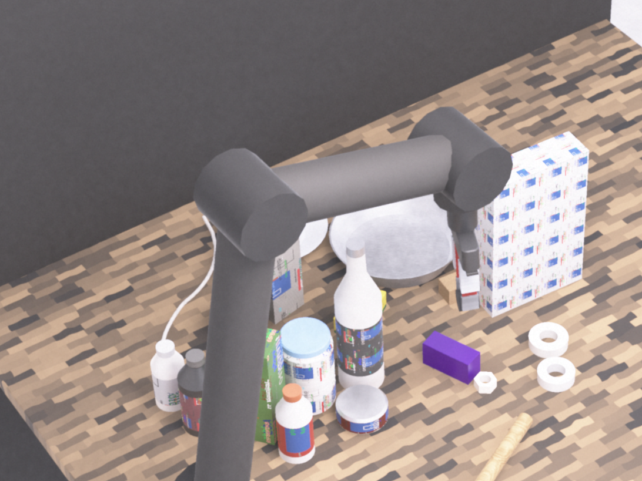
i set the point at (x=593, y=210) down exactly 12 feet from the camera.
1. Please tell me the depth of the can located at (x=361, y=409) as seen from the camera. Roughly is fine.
roughly 11 feet
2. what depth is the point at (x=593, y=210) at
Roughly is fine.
12 feet
